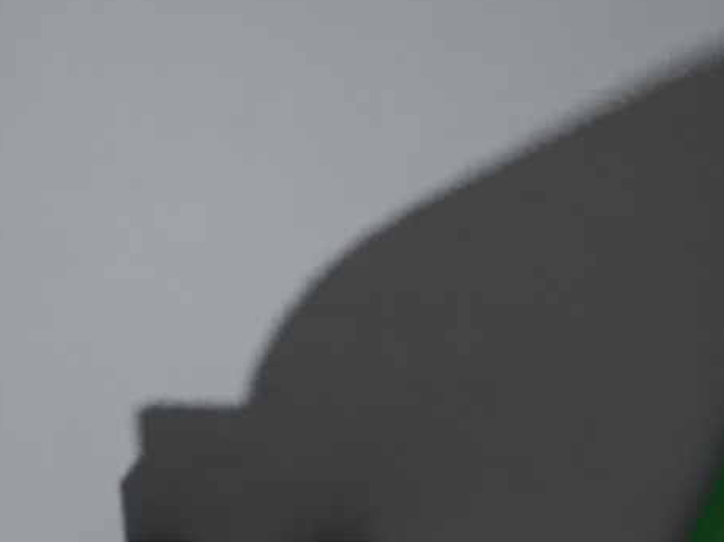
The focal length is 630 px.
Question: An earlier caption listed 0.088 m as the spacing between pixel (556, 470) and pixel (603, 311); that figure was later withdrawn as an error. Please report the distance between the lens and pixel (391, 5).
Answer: 0.069 m.

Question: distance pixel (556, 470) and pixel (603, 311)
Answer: 0.024 m.

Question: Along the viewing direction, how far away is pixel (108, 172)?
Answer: 0.07 m.

